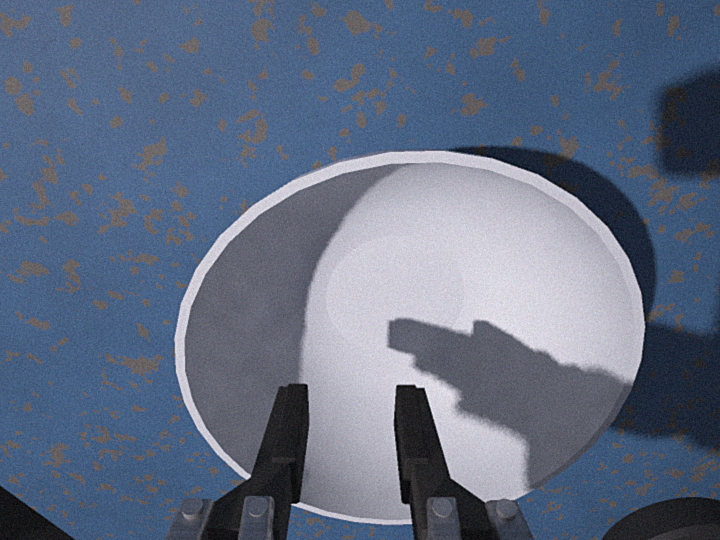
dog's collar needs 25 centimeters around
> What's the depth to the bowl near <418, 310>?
Roughly 20.1 centimeters.
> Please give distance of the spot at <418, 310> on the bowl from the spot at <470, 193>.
~6.3 centimeters
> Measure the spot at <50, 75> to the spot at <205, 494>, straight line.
They're about 22.7 centimeters apart.
